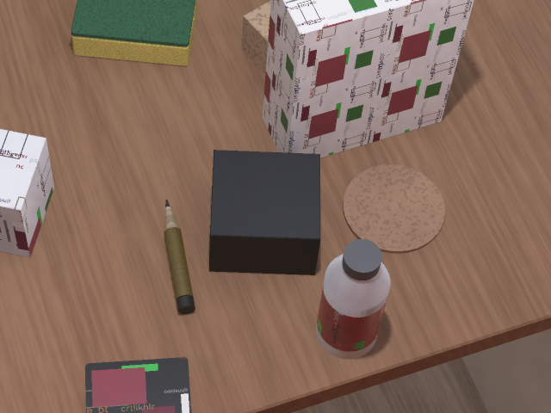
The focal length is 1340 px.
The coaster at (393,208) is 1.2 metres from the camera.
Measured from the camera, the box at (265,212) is 1.121 metres away.
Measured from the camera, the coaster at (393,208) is 1.2 metres away.
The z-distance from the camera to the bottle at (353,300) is 1.043 metres.
